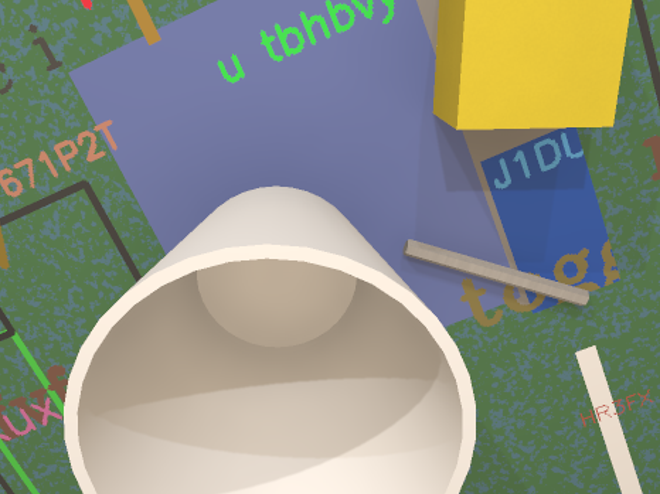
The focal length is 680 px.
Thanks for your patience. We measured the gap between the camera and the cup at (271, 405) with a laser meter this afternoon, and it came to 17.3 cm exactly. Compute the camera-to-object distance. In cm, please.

17.3

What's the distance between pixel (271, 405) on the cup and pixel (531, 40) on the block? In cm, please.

10.6

